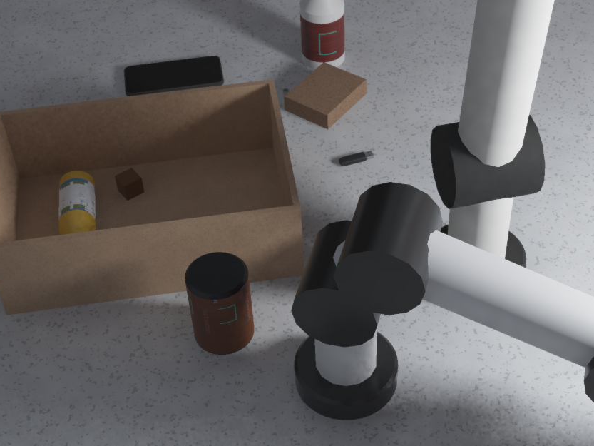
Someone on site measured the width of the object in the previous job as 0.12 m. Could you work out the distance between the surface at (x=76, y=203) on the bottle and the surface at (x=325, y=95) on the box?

about 0.41 m

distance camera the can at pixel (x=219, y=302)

about 1.24 m

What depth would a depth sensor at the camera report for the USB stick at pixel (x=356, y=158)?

about 1.54 m

